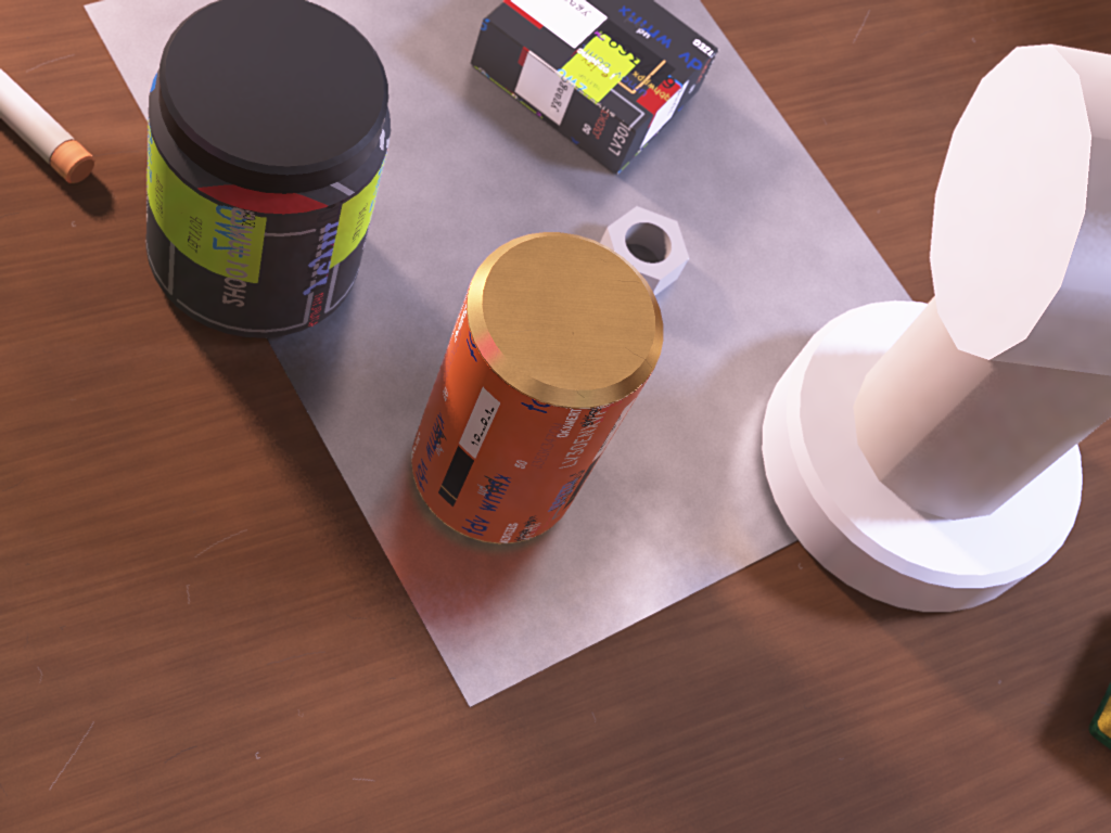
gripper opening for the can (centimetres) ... 6.3
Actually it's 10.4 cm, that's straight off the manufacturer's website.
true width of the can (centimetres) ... 10.4
